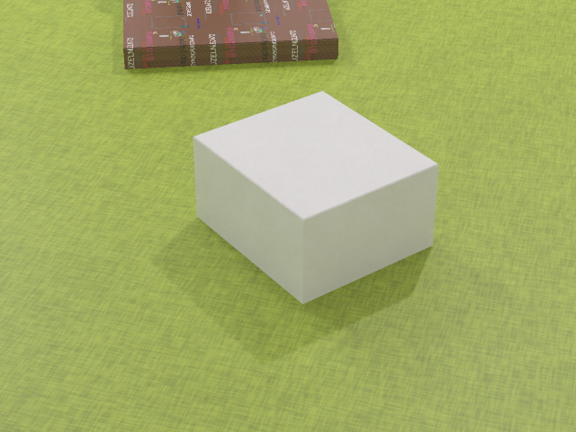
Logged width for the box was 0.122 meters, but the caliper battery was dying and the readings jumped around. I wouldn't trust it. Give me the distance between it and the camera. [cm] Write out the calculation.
True size ≈ 15.6 cm
Edges: (215, 232), (426, 156)
Size in the image = sqrt((426 - 215)^2 + (232 - 156)^2) = 224 px
Focal length ≈ 1280 px
Distance from the camera = focal length * true size / size in the image = 1280 * 15.6 / 224 = 89.1 cm
